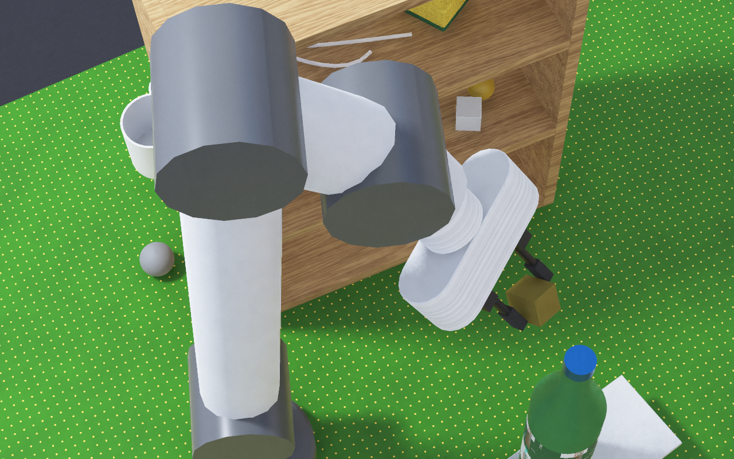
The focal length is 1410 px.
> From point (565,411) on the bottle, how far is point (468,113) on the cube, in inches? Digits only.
15.8
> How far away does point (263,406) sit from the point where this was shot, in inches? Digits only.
56
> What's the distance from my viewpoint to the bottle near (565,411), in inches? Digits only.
53.5
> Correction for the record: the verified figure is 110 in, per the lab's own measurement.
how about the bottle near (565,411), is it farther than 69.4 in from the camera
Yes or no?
yes
